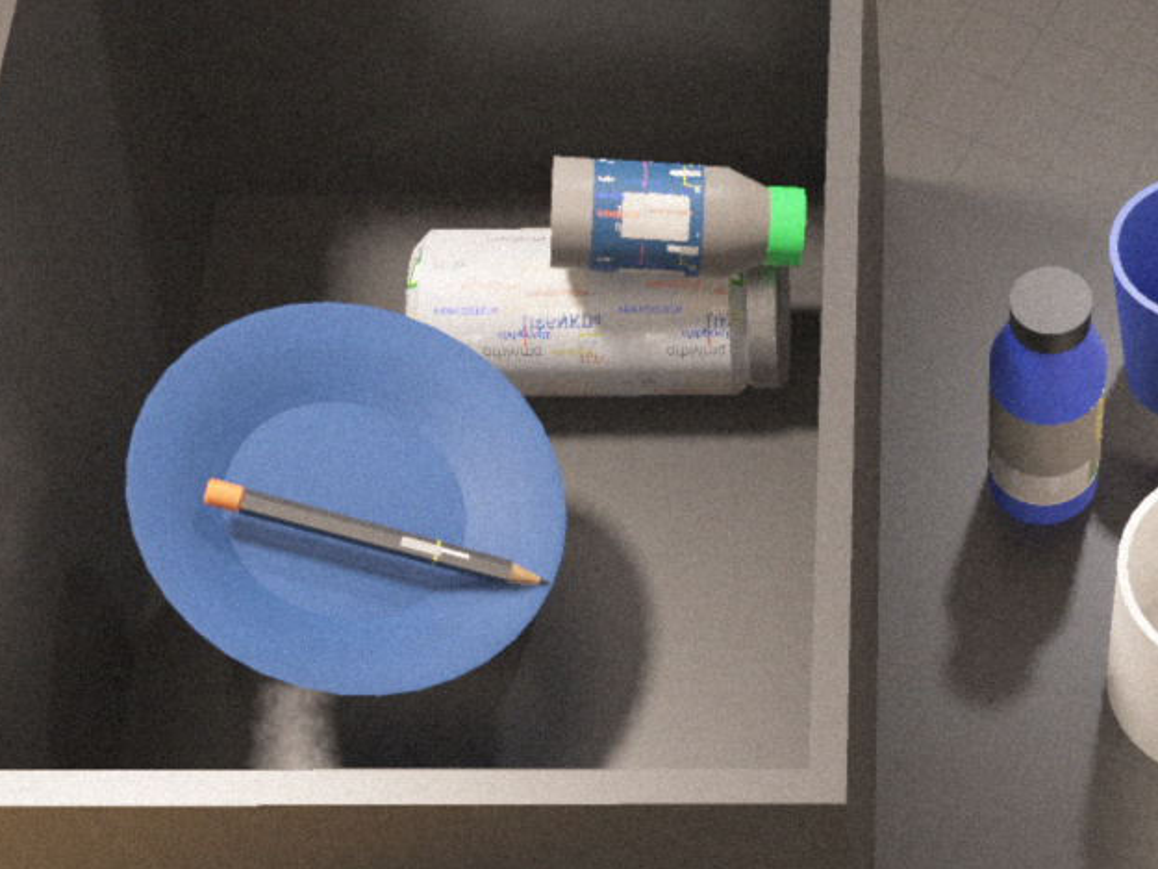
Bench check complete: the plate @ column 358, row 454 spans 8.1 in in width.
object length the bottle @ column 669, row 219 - 4.9 in
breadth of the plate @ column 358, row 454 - 8.1 in
